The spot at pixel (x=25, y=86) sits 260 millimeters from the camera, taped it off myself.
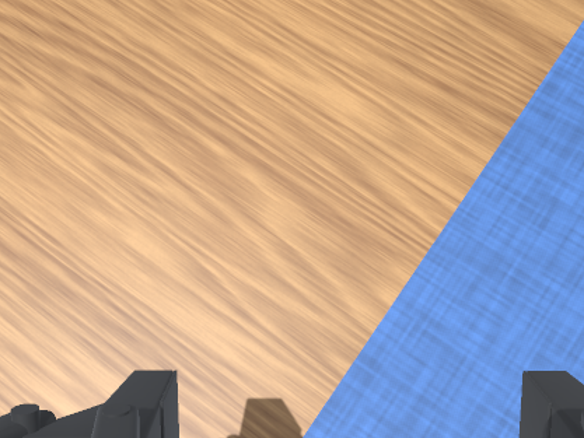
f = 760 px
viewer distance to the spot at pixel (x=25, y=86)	260 millimeters
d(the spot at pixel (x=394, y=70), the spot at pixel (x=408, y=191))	43 millimeters
